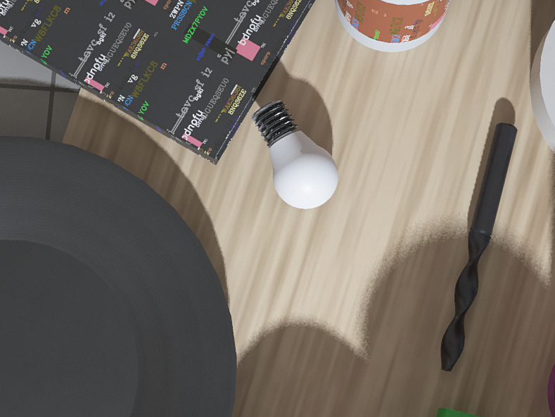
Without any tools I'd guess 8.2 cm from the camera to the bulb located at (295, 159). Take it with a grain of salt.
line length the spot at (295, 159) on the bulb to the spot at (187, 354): 9.8 cm
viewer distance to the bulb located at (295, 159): 55.8 cm
